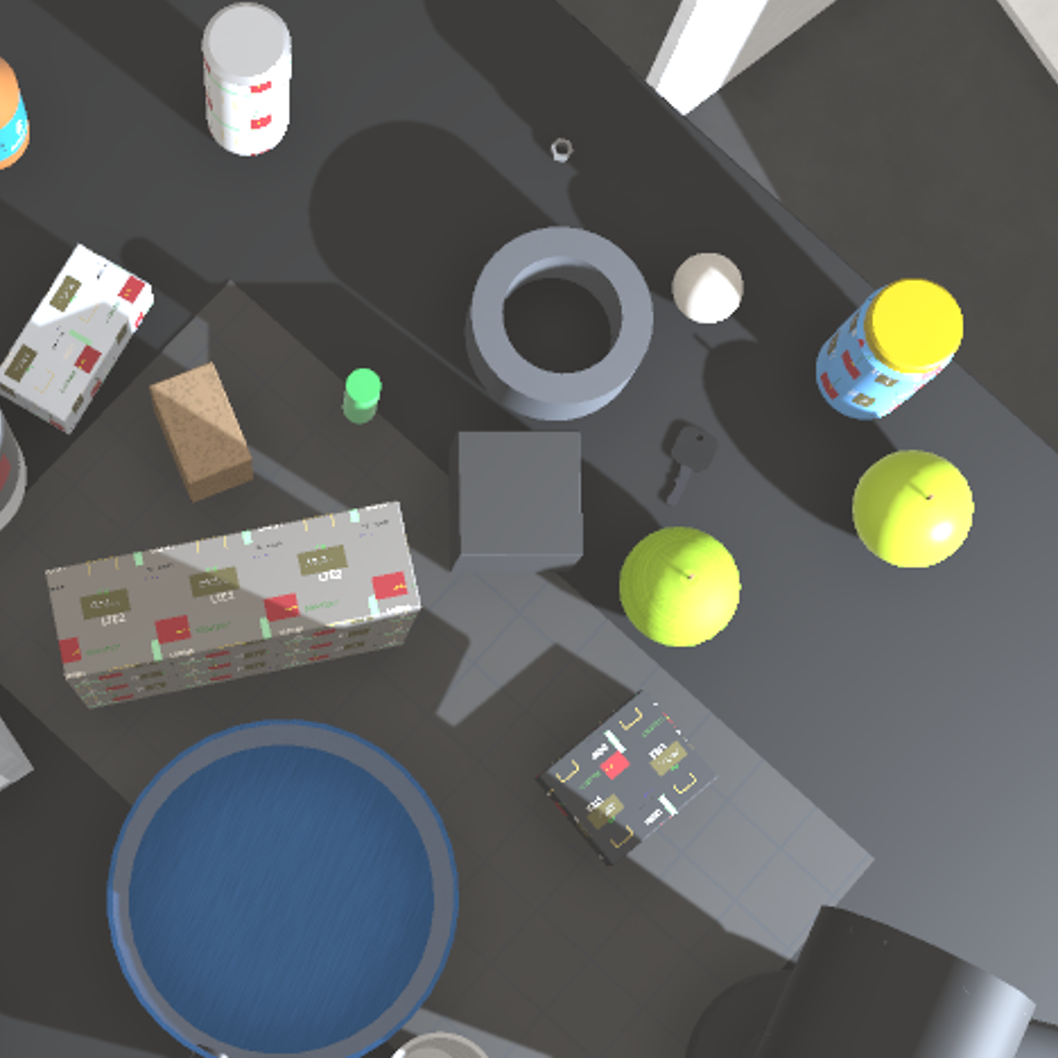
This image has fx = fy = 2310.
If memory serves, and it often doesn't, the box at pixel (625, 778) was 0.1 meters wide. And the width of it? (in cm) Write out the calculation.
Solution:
Depth ≈ 142.0 cm
Endpoints: (573, 822), (679, 733)
Size in the image = √((679 − 573)² + (822 − 733)²) = 138 px
True size = depth × size in the image ÷ focal length = 142.0 × 138 ÷ 2310 = 8.5 cm
